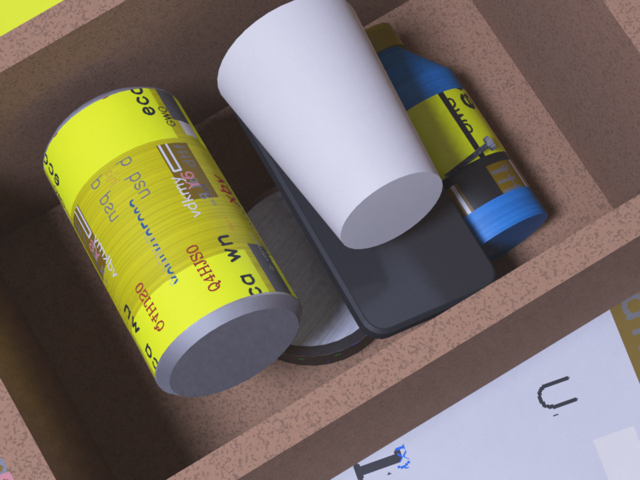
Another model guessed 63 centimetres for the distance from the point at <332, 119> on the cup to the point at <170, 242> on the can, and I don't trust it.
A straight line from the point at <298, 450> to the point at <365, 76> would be 16 centimetres long.
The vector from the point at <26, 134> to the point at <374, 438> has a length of 20 centimetres.
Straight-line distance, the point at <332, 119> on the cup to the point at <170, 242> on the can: 8 centimetres.
